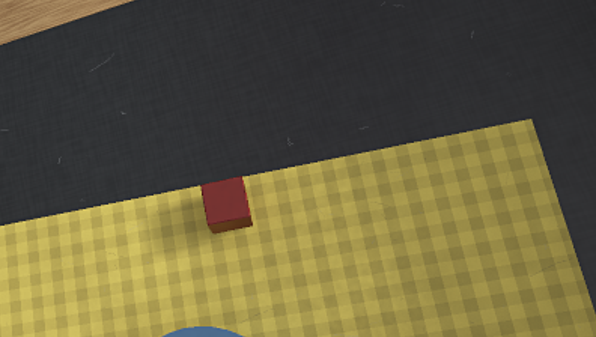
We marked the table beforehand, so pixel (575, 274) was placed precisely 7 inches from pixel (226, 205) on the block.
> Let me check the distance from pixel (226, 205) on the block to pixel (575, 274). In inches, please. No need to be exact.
7 inches.
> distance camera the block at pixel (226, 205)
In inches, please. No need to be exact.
About 12 inches.
